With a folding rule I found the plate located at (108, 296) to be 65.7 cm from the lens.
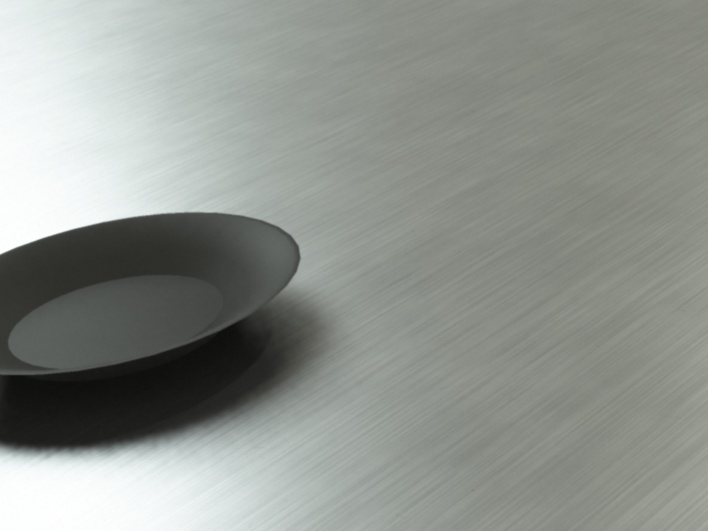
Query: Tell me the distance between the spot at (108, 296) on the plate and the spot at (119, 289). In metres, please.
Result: ~0.007 metres
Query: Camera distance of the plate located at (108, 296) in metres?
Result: 0.657 metres
